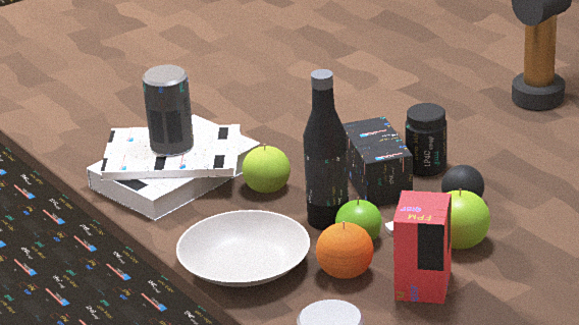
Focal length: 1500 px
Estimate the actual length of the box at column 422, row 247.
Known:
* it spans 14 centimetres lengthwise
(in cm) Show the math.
True size = 14.0 cm (given)
No estimate is needed, so the answer is 14.0 cm.
